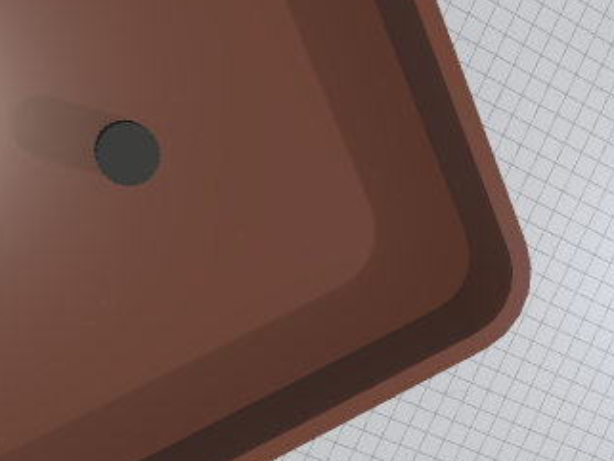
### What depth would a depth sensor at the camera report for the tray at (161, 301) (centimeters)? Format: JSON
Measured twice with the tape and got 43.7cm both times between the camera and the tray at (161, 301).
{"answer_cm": 43.7}

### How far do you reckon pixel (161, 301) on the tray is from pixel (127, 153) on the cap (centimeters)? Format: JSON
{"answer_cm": 7.8}

